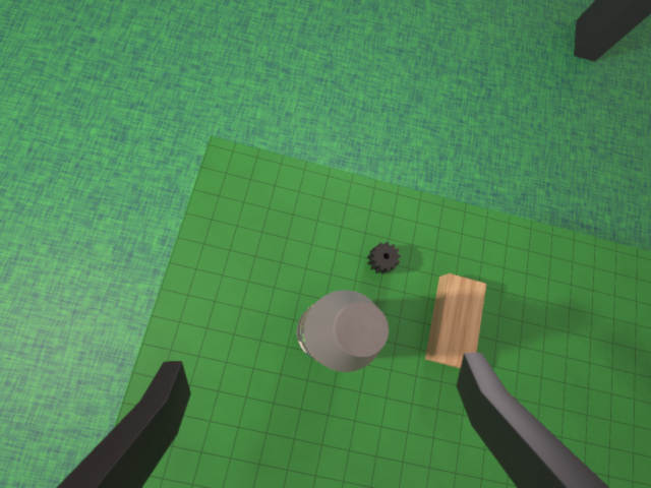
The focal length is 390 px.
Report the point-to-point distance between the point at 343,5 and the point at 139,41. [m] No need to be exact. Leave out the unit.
0.74

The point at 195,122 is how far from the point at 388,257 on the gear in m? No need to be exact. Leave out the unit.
1.09

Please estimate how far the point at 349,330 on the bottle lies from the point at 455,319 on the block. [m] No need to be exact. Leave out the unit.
0.2

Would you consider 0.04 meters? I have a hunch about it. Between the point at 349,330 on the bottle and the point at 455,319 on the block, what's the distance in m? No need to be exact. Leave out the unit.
0.2

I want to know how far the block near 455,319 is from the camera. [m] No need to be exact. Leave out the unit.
0.38

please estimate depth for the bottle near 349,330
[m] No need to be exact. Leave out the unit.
0.21

